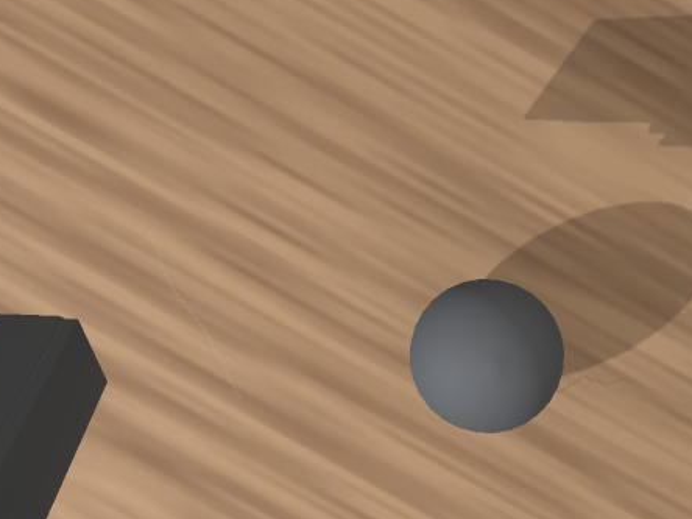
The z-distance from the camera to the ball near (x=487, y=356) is 122 millimetres.
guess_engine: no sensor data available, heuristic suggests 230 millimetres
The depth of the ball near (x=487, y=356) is 122 millimetres.
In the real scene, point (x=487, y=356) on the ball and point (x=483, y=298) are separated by 12 millimetres, point to point.
